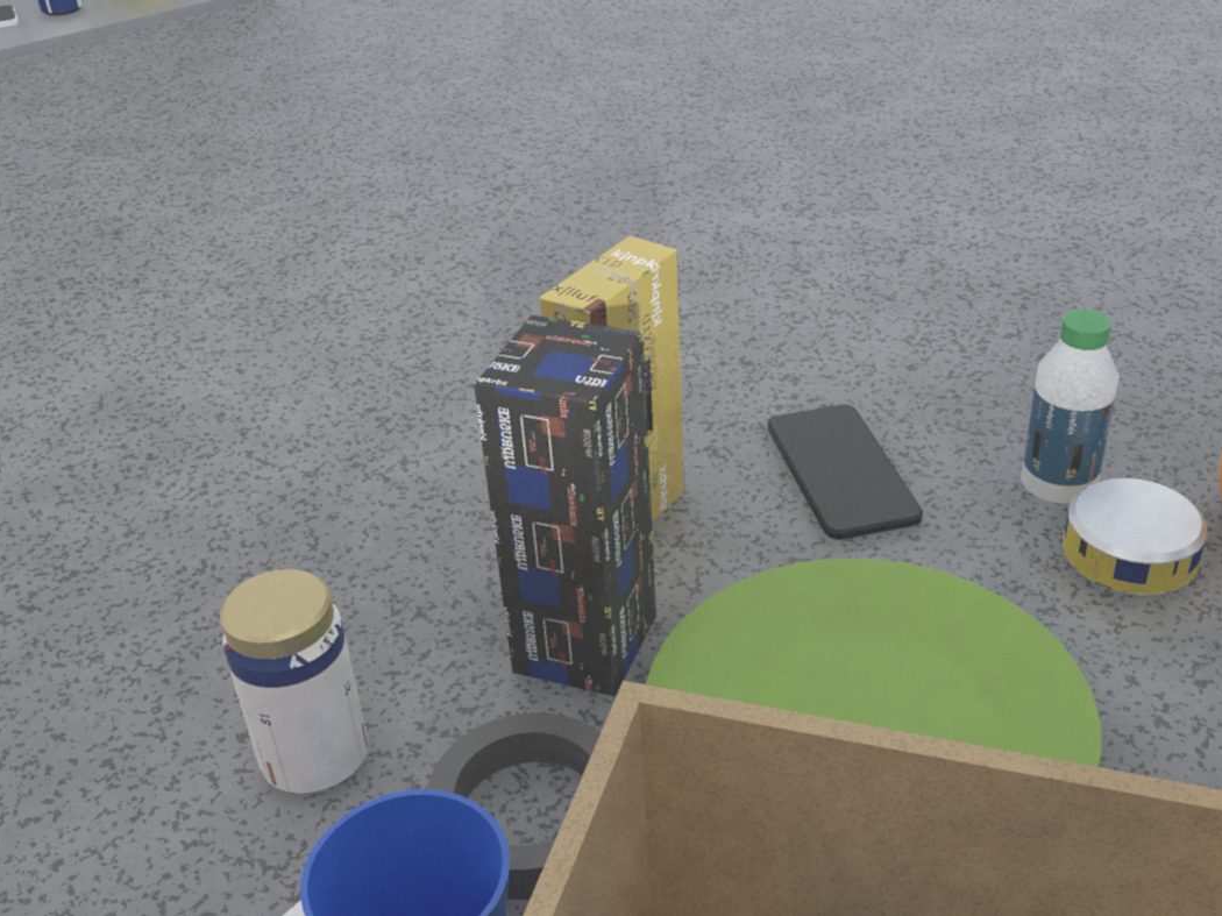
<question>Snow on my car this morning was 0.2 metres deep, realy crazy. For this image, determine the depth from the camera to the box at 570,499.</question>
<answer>Around 0.723 metres.</answer>
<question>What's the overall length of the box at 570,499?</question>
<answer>It's 0.218 metres long.</answer>
